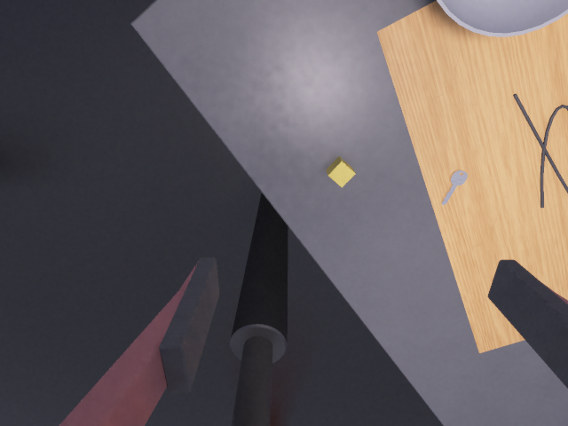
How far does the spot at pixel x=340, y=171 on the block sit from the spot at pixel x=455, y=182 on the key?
Approx. 149 millimeters
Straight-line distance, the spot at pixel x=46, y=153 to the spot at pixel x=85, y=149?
Approx. 159 millimeters
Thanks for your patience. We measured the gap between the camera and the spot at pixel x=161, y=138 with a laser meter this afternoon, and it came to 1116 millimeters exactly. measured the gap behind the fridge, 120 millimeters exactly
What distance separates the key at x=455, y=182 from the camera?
Approx. 360 millimeters
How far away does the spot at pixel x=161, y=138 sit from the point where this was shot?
1116 millimeters
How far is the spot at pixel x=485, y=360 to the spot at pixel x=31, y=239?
Approx. 1567 millimeters
